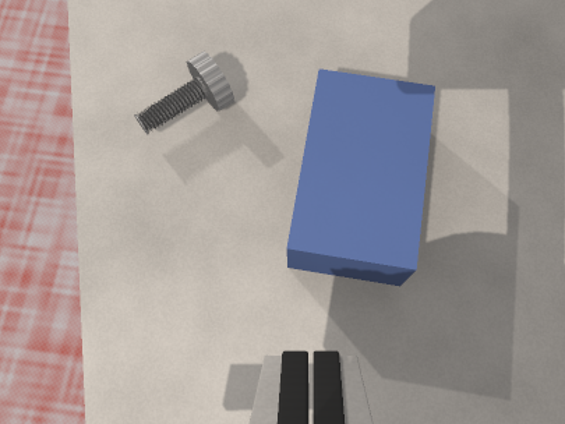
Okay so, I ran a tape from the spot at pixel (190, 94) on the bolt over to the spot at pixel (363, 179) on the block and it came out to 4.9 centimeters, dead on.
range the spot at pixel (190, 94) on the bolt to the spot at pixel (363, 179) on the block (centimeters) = 4.9
